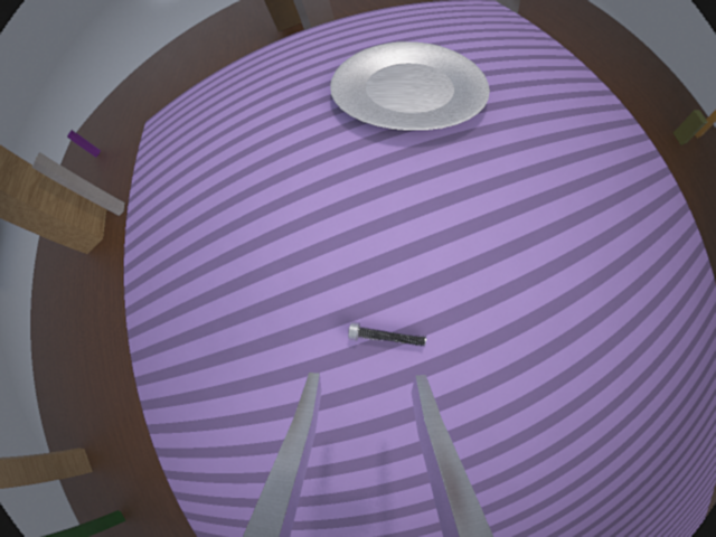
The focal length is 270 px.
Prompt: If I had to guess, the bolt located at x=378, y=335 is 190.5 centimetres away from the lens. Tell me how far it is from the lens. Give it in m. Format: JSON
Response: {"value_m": 0.204}

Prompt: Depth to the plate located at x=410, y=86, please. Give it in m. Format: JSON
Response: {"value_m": 0.272}

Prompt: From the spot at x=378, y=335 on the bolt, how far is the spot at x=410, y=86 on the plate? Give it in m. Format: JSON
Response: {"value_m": 0.29}

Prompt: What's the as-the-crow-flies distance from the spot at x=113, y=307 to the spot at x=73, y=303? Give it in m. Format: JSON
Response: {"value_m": 0.815}

